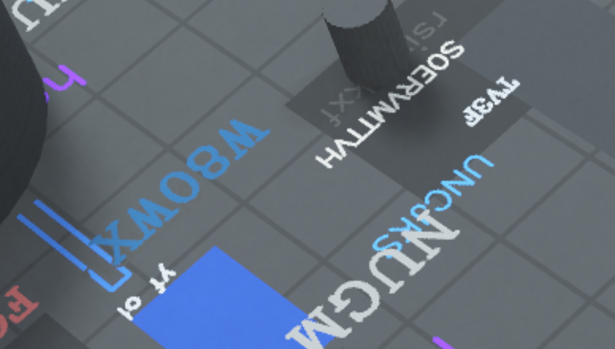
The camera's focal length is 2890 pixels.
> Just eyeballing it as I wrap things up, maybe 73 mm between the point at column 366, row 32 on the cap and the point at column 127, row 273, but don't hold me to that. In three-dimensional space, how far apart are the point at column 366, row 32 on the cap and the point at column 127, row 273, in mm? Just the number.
87
